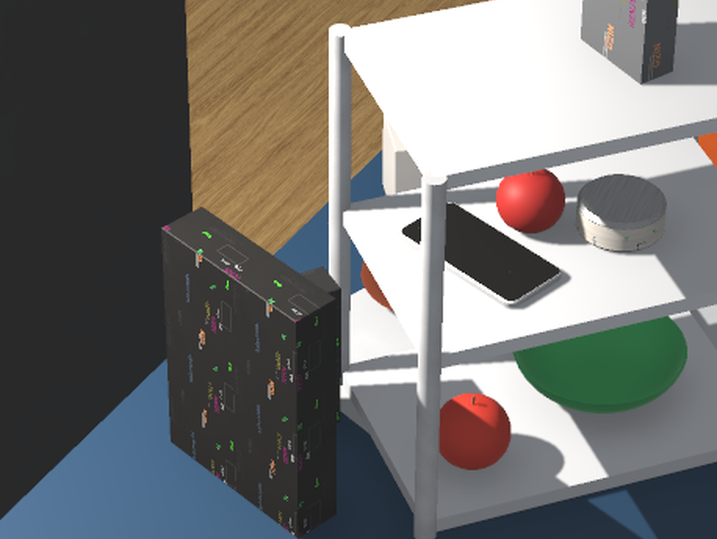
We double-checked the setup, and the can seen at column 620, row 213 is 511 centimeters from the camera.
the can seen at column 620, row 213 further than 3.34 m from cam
Yes
